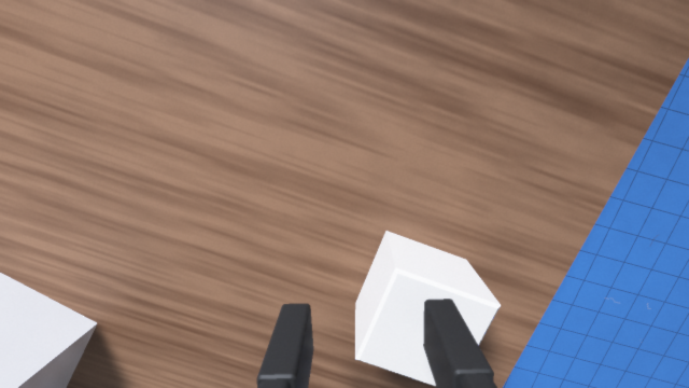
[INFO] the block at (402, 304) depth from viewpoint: 104 mm
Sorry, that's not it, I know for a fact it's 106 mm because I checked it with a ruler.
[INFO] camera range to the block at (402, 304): 106 mm
